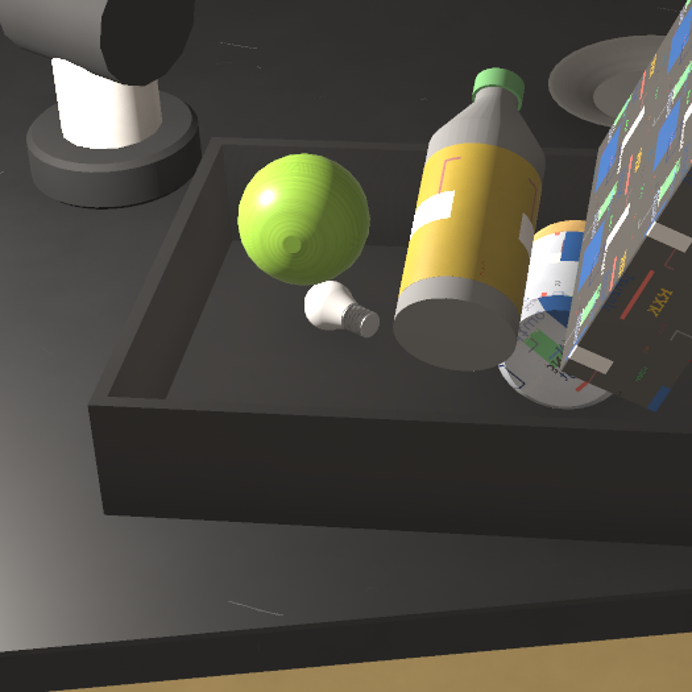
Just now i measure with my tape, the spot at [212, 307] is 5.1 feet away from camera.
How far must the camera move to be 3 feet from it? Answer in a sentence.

That would be 2.1 feet.

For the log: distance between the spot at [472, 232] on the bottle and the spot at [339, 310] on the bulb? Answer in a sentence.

I get 0.5 feet.

